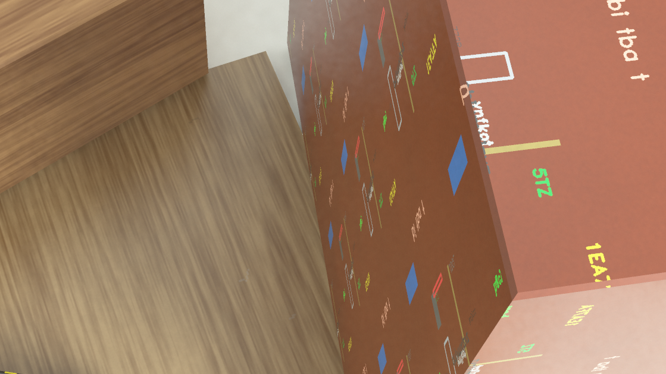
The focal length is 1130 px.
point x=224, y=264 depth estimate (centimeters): 36.9
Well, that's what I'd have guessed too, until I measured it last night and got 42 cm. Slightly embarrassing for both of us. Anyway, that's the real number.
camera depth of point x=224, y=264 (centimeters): 42
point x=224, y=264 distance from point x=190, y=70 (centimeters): 7.8
